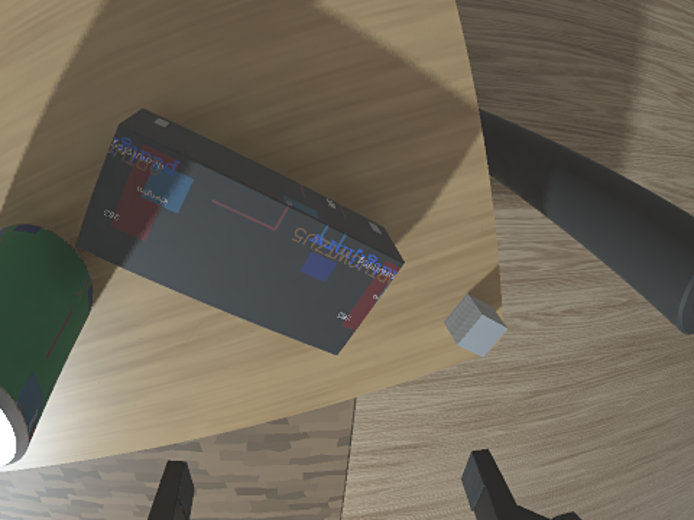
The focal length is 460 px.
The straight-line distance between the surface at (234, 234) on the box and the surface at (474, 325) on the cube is 14.7 cm.
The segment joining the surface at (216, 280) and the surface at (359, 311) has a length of 6.8 cm.
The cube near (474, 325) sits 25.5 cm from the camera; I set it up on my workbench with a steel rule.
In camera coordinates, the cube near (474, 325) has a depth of 25.5 cm.
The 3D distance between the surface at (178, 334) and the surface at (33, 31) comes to 18.5 cm.
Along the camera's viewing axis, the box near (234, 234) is 18.6 cm out.
